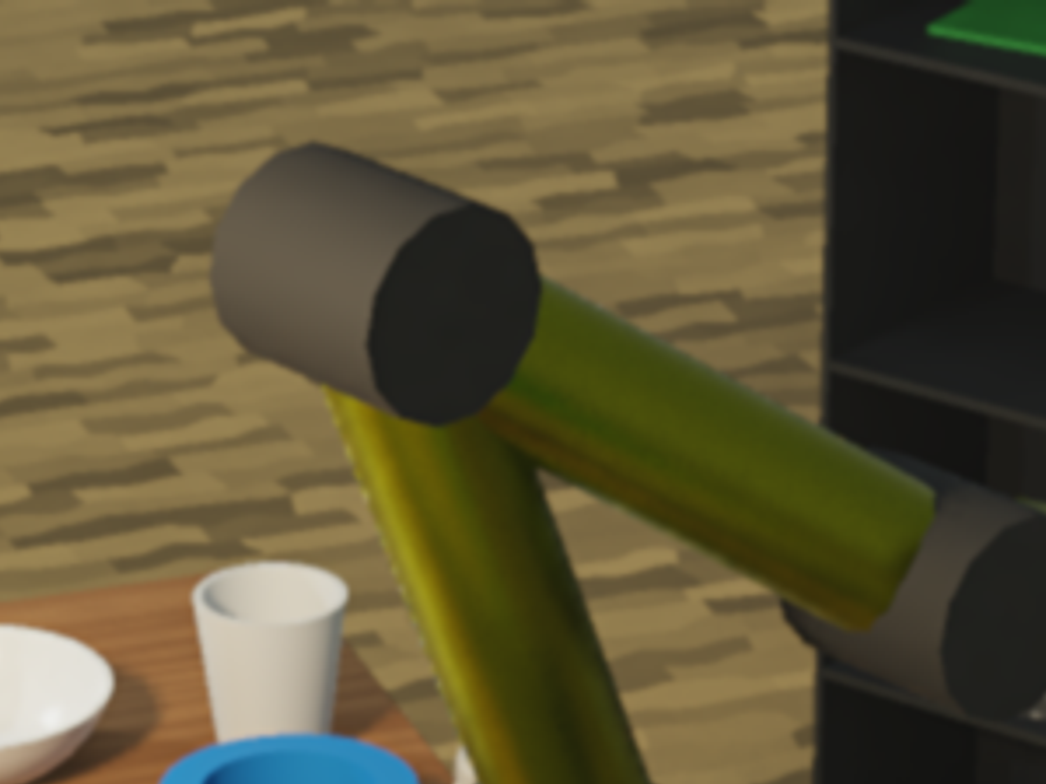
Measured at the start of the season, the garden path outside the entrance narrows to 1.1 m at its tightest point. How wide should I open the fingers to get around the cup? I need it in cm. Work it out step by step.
Distance ≈ 265.3 cm
Endpoints: (205, 655), (337, 645)
Apparent span = √((337 - 205)² + (655 - 645)²) = 132 px
Focal length ≈ 5960 px
Actual span = distance × apparent span / focal length = 265.3 × 132 / 5960 = 5.9 cm
